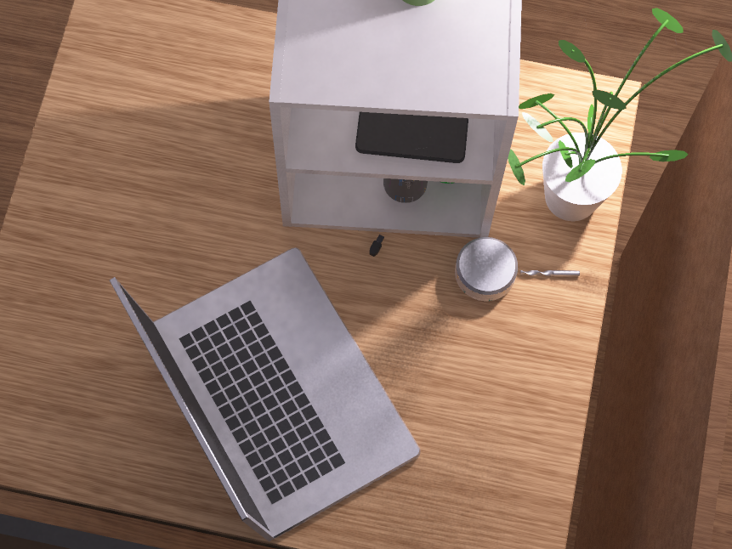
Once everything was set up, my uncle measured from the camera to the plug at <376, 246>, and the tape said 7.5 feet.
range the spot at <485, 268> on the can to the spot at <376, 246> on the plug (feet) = 0.6
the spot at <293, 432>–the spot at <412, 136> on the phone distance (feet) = 1.6
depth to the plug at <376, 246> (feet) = 7.5
